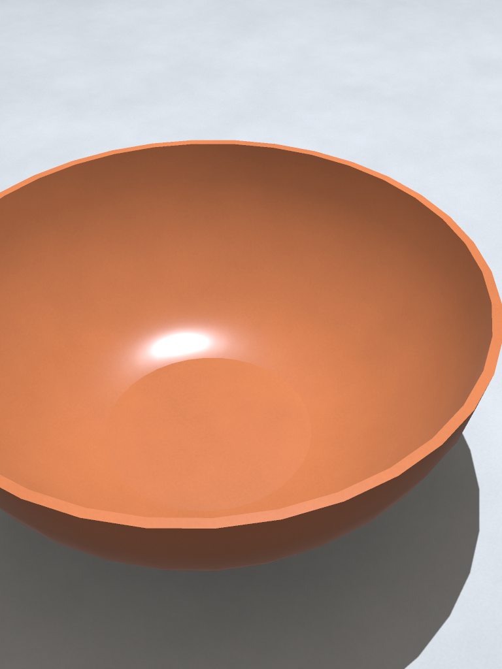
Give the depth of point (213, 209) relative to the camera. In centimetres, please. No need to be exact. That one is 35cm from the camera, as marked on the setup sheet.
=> 35cm
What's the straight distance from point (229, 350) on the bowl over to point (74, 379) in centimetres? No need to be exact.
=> about 6cm
